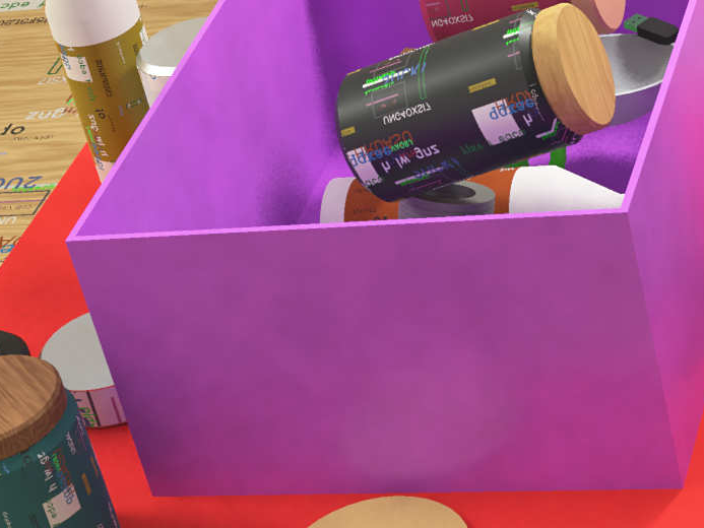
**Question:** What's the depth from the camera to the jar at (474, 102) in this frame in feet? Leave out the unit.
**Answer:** 4.4

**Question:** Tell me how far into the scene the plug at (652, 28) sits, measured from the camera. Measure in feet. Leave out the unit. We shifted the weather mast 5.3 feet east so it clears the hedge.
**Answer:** 5.1

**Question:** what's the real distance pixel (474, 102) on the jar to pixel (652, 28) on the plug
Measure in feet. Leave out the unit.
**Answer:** 0.8

